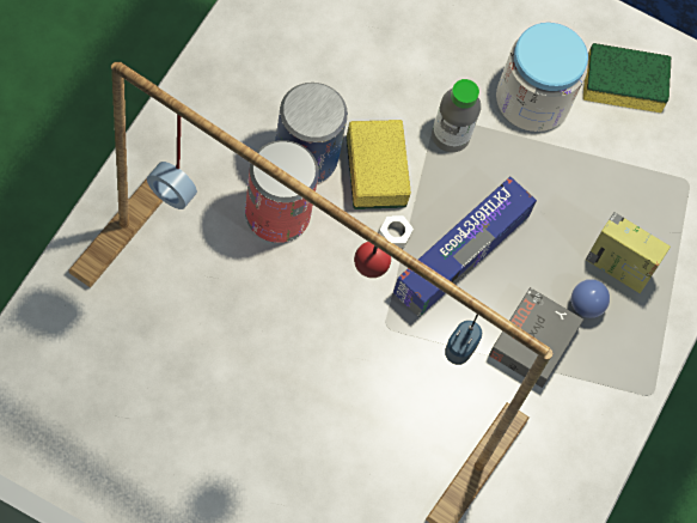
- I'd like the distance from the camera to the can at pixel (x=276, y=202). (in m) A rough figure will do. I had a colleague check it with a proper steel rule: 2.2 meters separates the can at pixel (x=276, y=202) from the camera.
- 2.2 meters
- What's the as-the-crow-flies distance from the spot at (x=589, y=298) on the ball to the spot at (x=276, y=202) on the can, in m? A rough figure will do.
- roughly 0.4 meters
